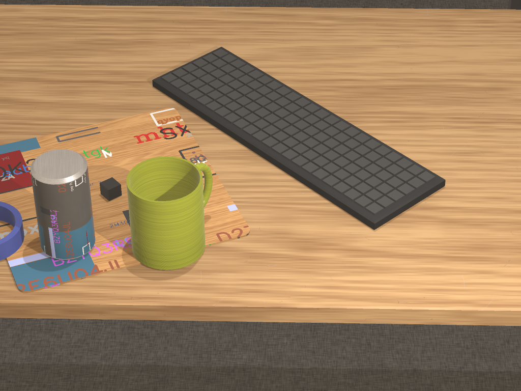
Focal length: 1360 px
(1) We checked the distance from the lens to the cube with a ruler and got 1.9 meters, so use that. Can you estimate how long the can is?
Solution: Roughly 0.15 meters
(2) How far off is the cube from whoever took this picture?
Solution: 1.9 meters
